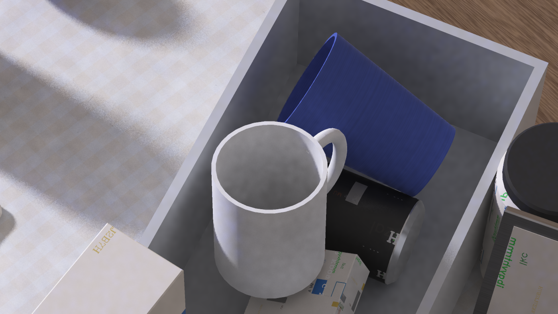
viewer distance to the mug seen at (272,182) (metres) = 1.5
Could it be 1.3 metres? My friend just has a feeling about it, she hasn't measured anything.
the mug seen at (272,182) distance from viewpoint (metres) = 1.5
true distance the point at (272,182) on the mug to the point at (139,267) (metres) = 0.3
